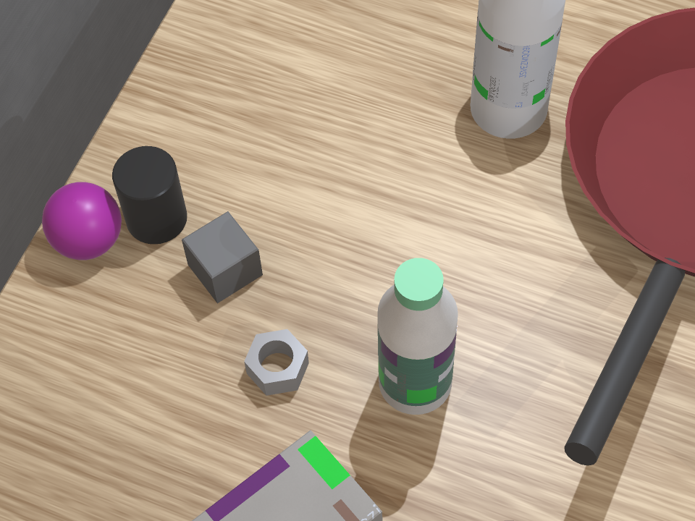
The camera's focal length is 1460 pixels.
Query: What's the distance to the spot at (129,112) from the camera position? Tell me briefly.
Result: About 113.7 centimetres from the camera.
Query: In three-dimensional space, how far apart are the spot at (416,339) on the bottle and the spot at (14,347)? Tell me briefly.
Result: It's about 30.9 centimetres.
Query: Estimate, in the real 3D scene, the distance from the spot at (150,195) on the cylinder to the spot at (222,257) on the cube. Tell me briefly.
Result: Looks like 6.7 centimetres.
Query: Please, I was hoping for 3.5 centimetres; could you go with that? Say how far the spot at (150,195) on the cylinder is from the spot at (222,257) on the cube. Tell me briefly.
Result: That's roughly 6.7 centimetres.
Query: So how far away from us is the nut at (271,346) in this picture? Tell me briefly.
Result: That's 102.2 centimetres.
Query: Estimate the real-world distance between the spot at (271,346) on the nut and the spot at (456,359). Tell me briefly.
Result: I'd say 13 centimetres.
